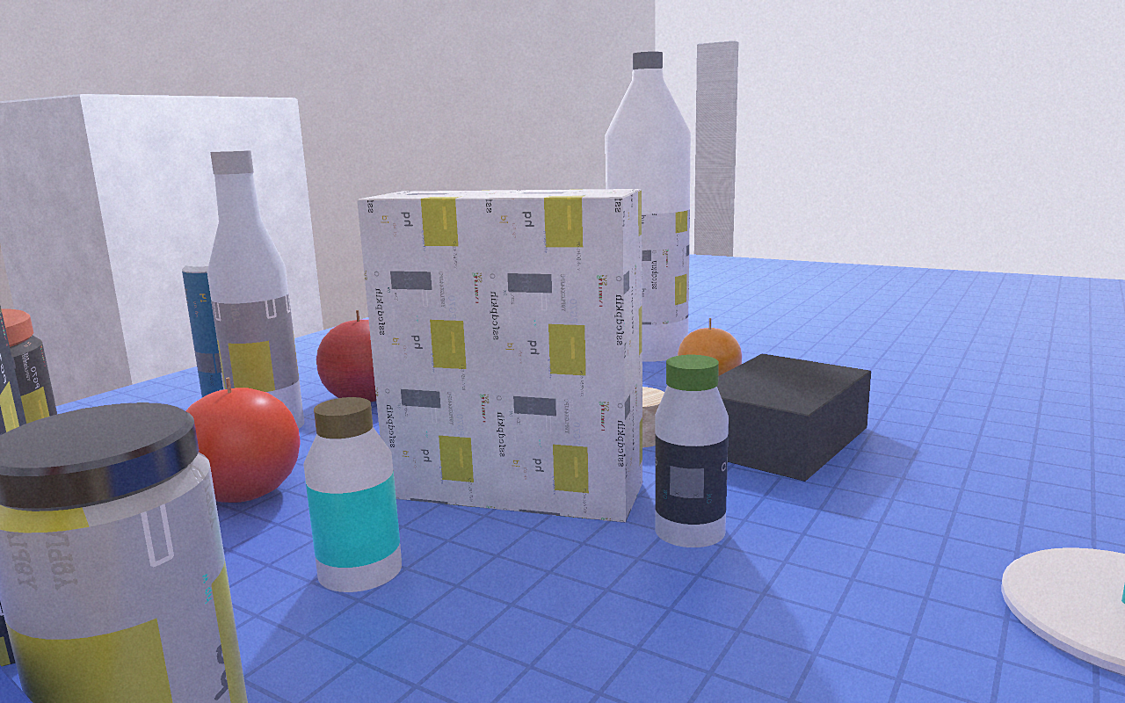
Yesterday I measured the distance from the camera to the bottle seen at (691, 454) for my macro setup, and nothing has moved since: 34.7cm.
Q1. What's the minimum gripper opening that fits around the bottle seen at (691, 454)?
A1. 3.1cm

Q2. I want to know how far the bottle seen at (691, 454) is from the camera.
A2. It's 34.7cm.

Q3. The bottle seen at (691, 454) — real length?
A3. It's 8.5cm long.

